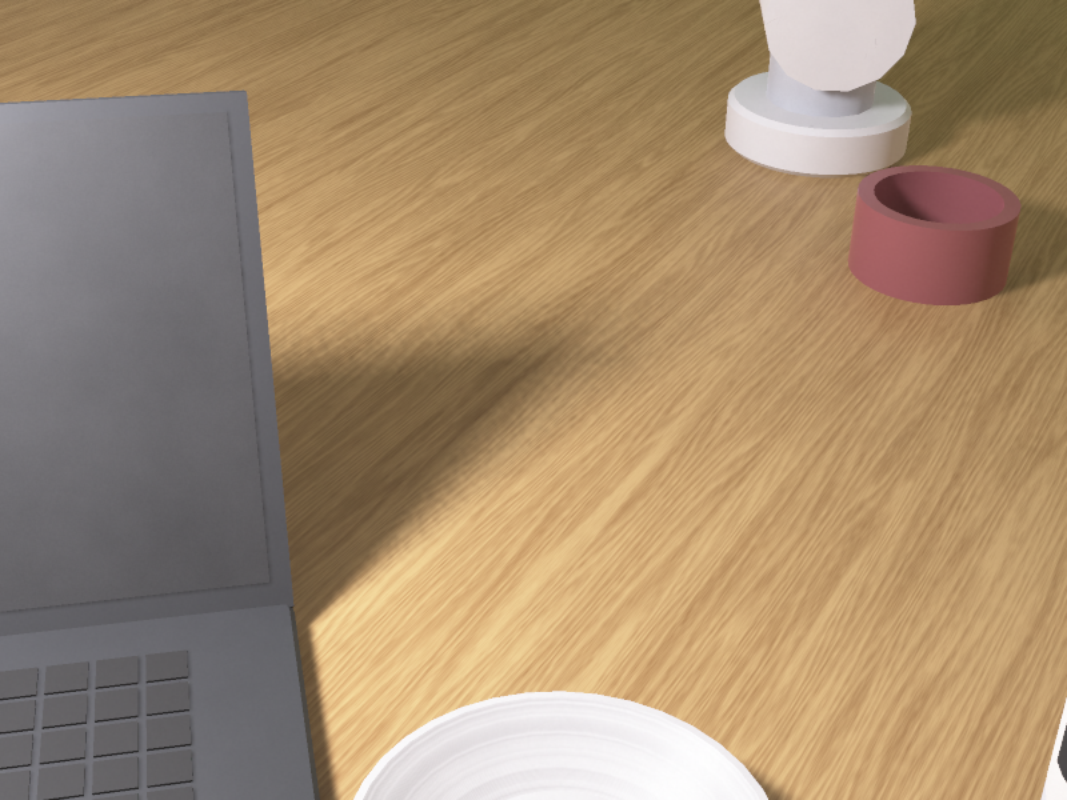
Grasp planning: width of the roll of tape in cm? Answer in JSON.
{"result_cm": 9}

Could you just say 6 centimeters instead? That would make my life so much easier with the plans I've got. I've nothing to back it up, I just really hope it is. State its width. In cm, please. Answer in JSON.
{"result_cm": 9}

